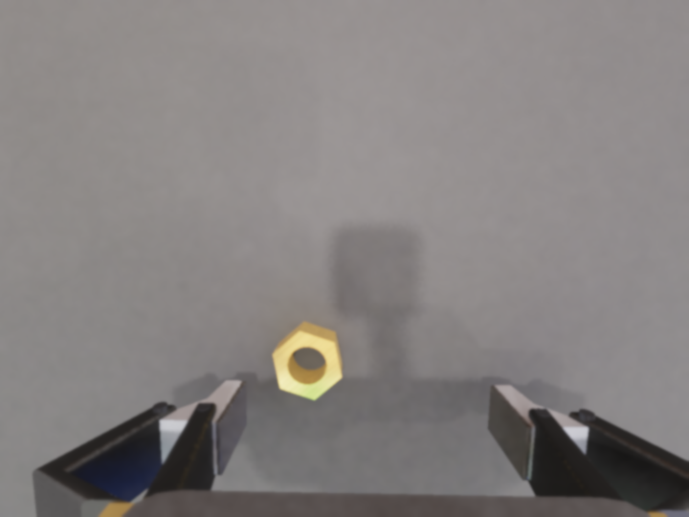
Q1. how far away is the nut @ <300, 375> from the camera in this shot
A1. ~14.2 centimeters

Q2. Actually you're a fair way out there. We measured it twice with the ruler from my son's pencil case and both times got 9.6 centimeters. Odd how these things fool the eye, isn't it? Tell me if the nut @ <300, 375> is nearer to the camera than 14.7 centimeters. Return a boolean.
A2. true

